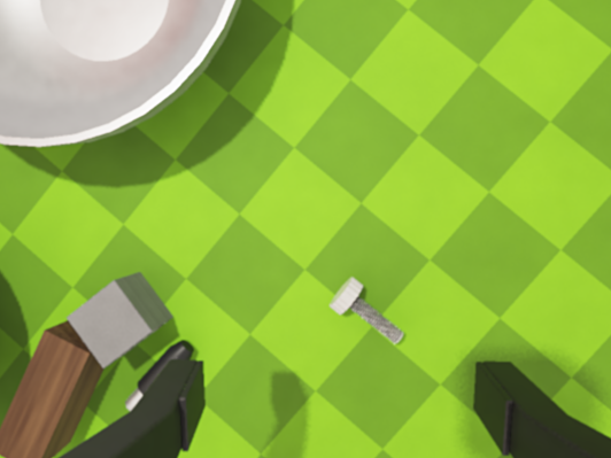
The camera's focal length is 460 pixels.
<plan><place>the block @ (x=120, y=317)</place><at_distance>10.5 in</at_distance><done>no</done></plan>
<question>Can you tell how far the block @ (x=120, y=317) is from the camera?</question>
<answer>about 8.8 in</answer>
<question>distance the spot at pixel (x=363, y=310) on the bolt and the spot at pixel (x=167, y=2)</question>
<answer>about 7.7 in</answer>
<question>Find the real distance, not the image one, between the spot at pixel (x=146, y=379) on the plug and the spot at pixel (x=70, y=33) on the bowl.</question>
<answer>about 7.6 in</answer>
